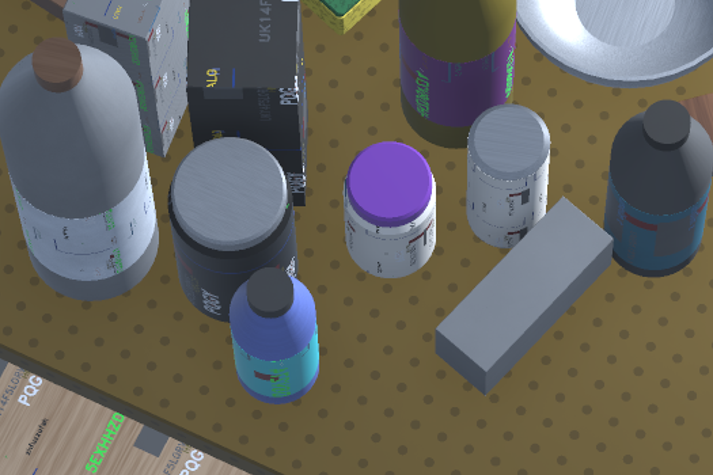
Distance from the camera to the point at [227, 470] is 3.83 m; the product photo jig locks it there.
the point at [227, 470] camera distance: 3.83 m
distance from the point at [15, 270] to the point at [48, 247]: 0.09 m
